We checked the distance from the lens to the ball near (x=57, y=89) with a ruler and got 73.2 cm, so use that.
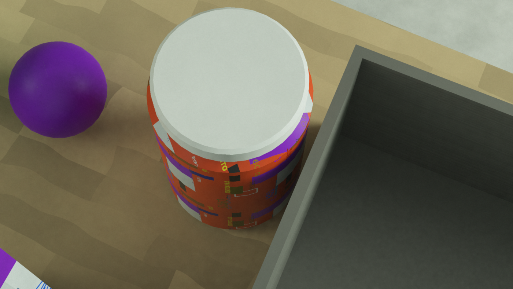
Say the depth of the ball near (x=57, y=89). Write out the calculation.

Distance = 73.2 cm (given)
Answer: 73.2 cm
